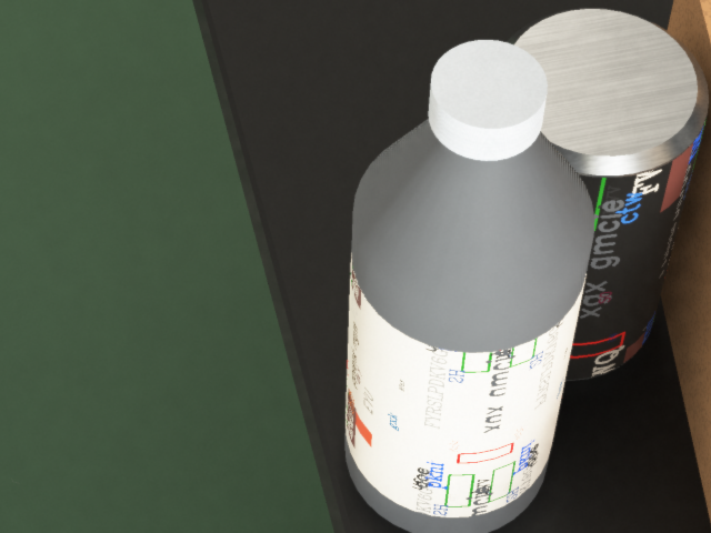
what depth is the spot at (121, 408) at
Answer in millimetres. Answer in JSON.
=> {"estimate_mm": 1396}
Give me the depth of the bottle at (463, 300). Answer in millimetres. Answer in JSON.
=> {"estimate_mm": 543}
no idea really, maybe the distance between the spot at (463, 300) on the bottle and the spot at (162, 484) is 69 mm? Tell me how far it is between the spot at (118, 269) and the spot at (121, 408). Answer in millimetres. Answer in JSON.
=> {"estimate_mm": 118}
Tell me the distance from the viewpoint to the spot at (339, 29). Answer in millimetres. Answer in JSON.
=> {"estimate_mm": 777}
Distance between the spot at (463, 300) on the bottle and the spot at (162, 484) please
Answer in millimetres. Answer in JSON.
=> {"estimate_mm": 846}
